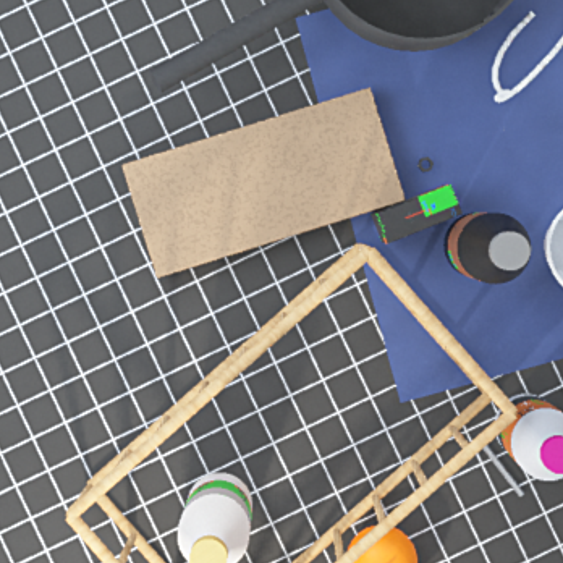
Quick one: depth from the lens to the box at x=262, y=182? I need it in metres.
1.48
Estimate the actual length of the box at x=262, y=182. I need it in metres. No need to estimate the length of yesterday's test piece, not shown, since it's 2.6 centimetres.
0.23
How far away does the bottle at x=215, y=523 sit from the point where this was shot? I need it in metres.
1.33
